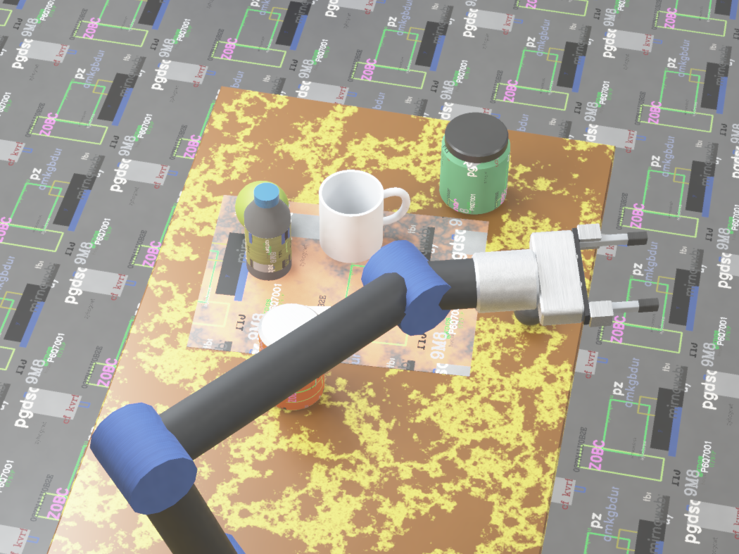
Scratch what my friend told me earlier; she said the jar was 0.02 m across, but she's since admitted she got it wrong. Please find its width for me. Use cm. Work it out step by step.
Depth ~ 259.8 cm
Edges: (440, 161), (508, 164)
Size in pixels = sqrt((508 - 440)**2 + (164 - 161)**2) = 68 px
Focal length ~ 2110 px
Physical size = depth * size in pixels / focal length = 259.8 * 68 / 2110 = 8.4 cm
